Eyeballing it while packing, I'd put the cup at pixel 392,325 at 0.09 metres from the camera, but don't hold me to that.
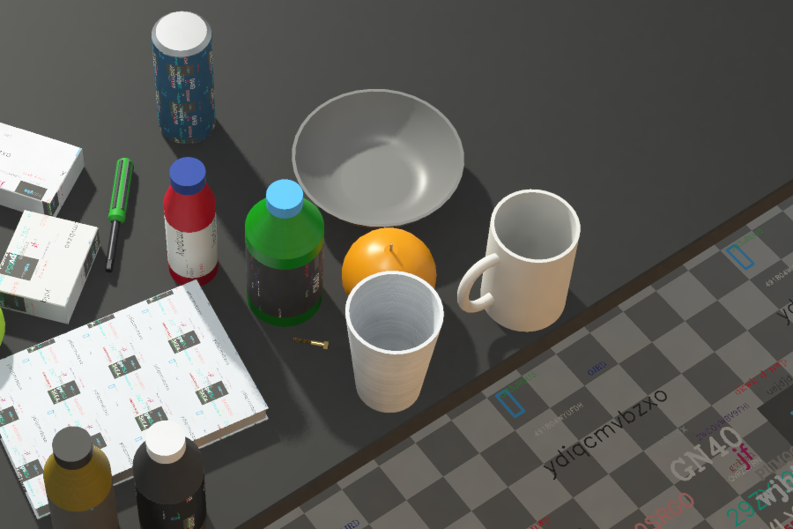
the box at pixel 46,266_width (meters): 0.07
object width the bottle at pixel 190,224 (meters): 0.04
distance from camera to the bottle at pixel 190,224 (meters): 1.67
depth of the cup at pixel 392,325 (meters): 1.66
